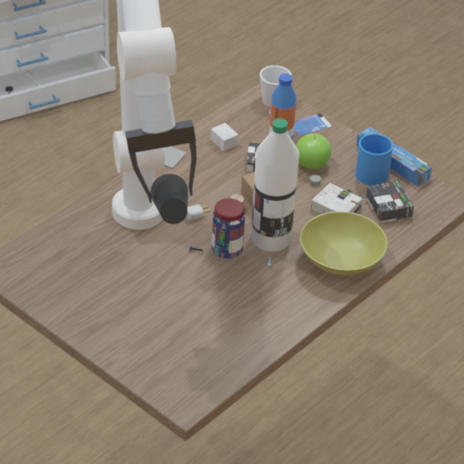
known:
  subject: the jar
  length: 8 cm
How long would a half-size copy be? 4 cm
